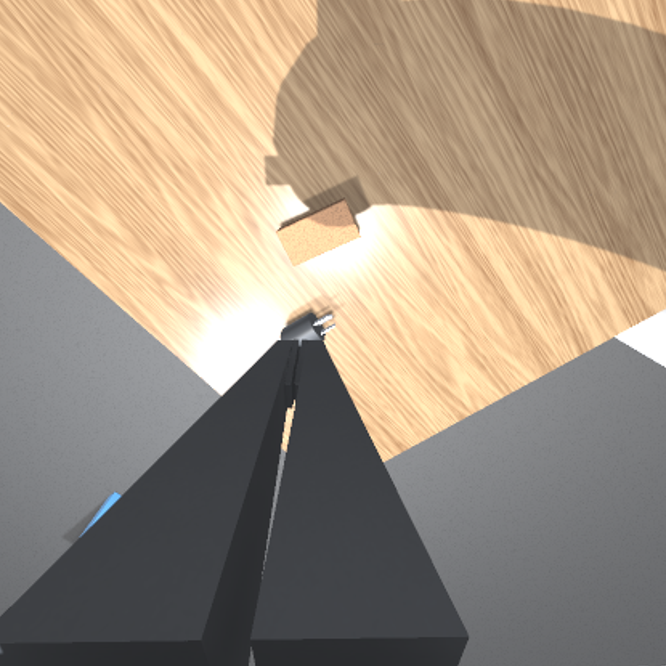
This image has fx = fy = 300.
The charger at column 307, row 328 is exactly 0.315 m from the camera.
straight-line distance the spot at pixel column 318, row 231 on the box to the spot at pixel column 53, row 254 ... 1.468 m
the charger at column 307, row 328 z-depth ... 0.315 m
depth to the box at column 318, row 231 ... 0.27 m
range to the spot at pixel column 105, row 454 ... 1.751 m
